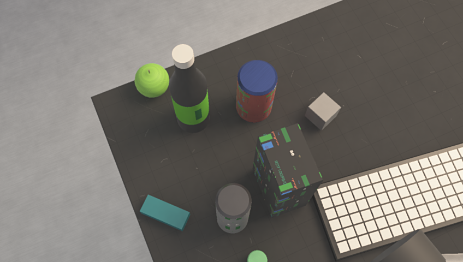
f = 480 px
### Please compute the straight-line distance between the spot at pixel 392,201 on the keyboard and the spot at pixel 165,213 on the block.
Just about 38.6 cm.

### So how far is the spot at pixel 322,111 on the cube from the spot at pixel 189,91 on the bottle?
roughly 25.5 cm

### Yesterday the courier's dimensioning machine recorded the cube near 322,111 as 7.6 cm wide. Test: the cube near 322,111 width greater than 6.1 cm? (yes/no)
yes

